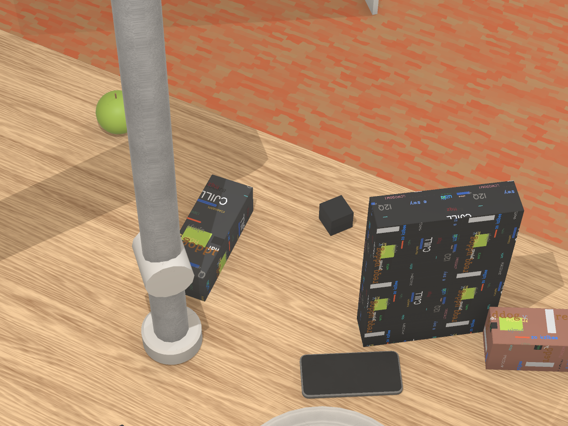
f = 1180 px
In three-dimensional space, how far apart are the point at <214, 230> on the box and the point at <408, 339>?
0.32 m
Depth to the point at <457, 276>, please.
1.59 m
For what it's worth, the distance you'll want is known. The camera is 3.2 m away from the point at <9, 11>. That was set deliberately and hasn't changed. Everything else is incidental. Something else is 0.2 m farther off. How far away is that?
3.4 m
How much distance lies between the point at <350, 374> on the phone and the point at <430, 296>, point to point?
0.16 m
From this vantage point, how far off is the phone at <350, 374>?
1.66 m
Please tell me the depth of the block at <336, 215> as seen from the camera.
1.79 m
